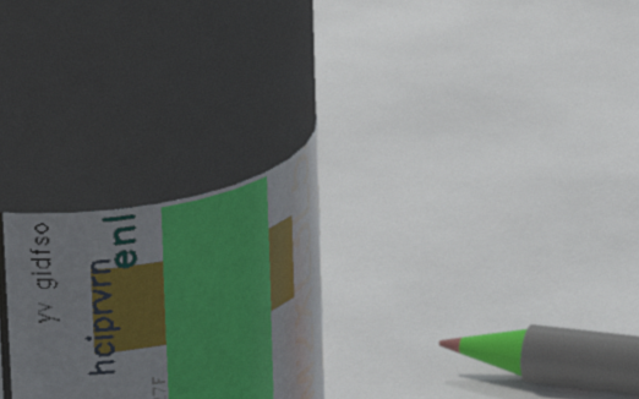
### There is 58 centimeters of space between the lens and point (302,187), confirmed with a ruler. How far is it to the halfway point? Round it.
29 centimeters

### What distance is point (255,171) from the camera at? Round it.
roughly 57 centimeters

